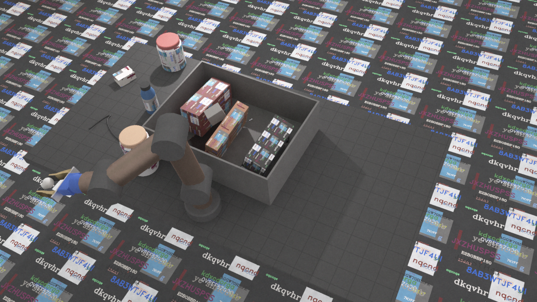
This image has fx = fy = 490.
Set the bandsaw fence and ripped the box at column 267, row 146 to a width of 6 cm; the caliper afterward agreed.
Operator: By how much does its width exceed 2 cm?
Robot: 4 cm
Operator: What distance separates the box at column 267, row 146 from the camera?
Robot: 117 cm
